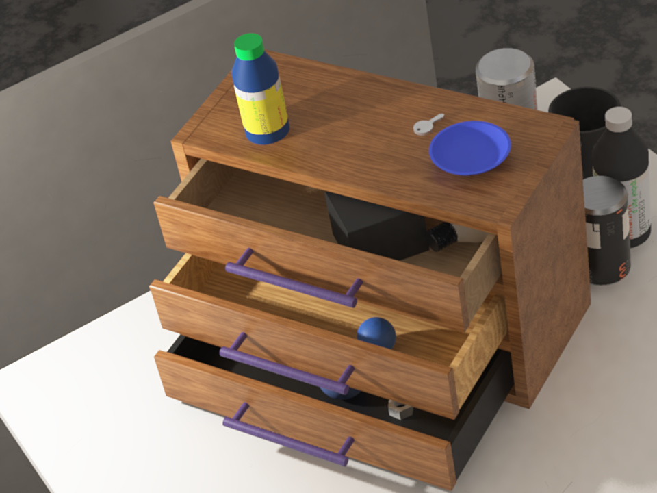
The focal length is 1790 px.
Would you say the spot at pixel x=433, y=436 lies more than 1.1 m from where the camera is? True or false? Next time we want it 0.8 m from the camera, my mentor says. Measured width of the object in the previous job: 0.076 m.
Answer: True
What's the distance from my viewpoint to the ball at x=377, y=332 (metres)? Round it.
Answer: 1.9
